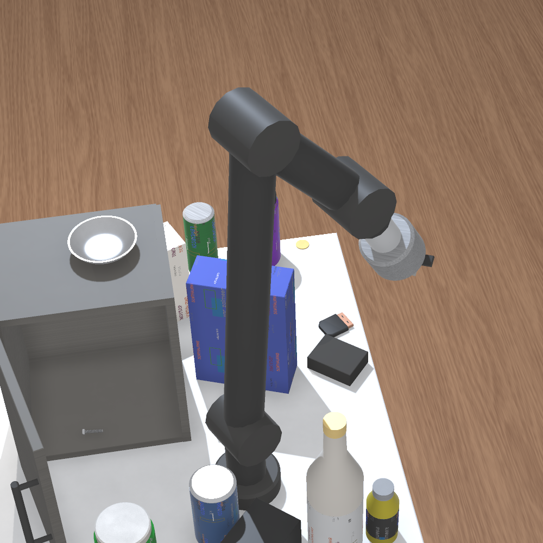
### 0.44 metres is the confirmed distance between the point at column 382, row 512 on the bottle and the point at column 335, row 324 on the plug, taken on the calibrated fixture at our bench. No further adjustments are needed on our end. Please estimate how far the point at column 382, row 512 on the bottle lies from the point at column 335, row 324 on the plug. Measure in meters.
0.44 metres

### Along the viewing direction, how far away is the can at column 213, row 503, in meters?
1.88 metres

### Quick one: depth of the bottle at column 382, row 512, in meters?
1.91 metres

